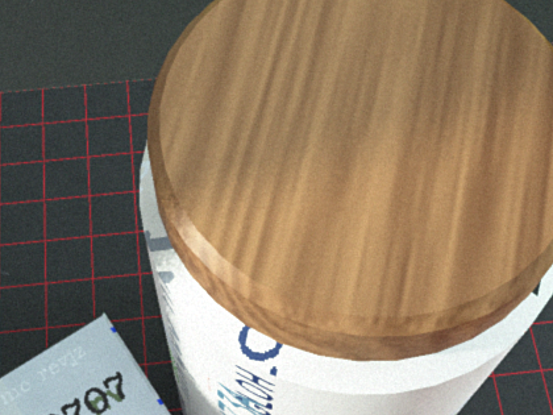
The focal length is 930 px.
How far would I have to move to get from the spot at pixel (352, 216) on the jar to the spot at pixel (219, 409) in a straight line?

about 2.6 inches

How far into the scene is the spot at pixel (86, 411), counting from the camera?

about 7.3 inches

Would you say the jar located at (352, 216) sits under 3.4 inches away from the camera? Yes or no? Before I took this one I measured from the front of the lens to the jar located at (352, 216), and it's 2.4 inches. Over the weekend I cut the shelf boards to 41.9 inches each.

yes

